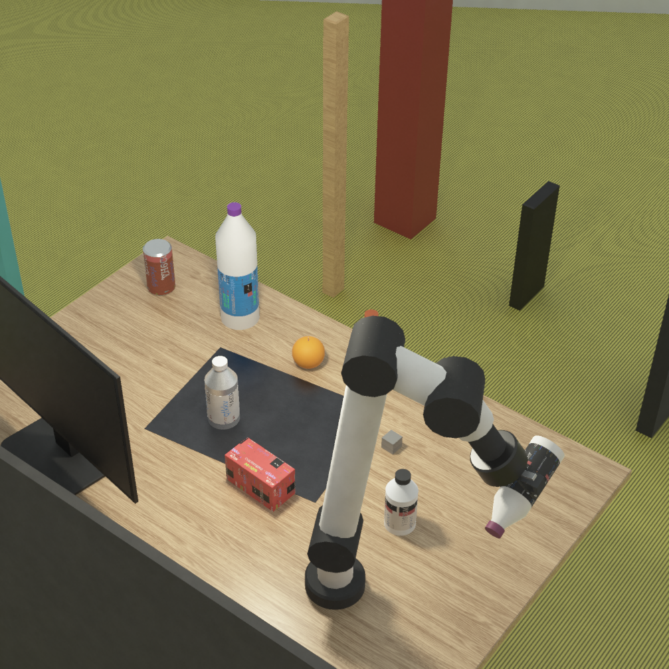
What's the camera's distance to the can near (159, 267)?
The z-distance from the camera to the can near (159, 267) is 284 centimeters.
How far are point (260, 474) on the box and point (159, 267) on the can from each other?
The 3D distance between point (260, 474) on the box and point (159, 267) on the can comes to 67 centimeters.
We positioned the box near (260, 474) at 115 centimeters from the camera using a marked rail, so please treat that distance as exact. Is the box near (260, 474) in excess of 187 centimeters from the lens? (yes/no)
No
